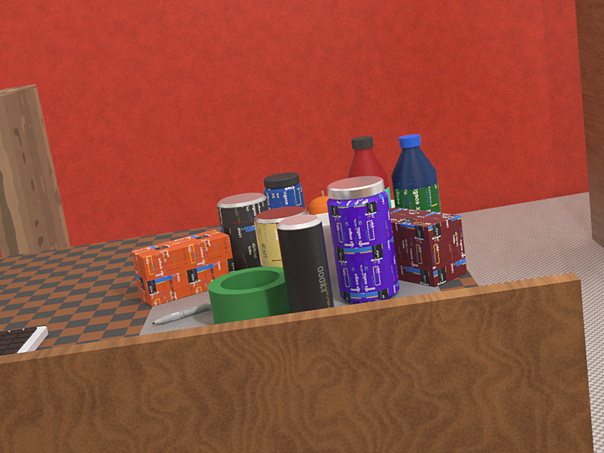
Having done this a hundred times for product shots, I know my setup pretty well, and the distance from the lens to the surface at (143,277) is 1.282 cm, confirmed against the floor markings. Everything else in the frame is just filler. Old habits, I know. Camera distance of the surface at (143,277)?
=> I think there's been a mix-up: it looks like 1.282 m, not 1.282 cm.
